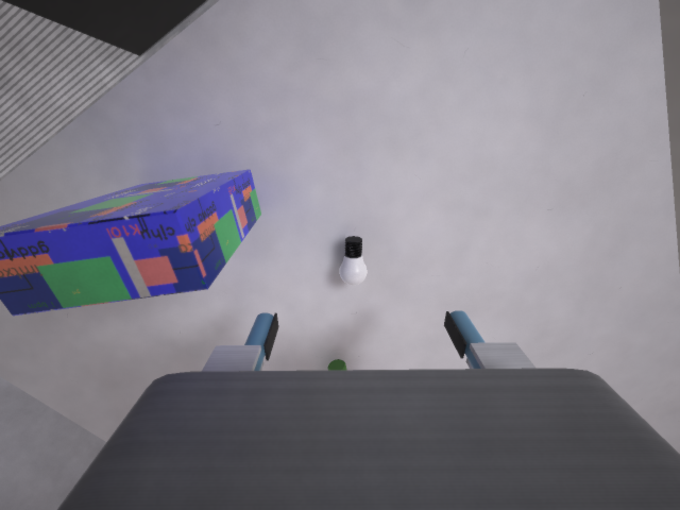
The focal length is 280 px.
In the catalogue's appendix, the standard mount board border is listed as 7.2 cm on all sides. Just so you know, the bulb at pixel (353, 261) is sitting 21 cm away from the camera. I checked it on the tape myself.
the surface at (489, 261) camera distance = 23.8 cm
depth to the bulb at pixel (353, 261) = 21 cm
